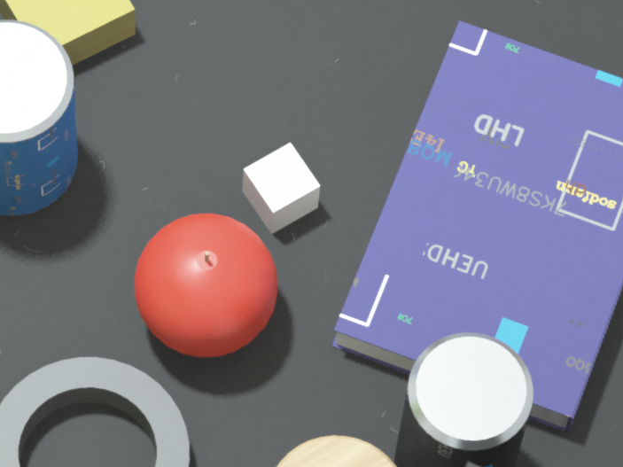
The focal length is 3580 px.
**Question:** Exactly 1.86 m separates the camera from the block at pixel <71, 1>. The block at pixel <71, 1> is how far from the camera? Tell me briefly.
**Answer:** The block at pixel <71, 1> has a depth from the camera of 1.86 m.

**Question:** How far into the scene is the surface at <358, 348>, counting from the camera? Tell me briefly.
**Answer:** The distance from the camera to the surface at <358, 348> is 1.82 m.

